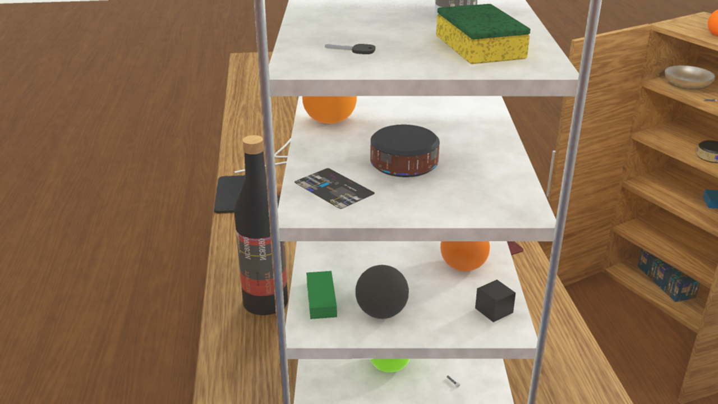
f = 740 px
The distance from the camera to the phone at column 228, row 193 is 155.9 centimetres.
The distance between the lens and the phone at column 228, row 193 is 155.9 centimetres.
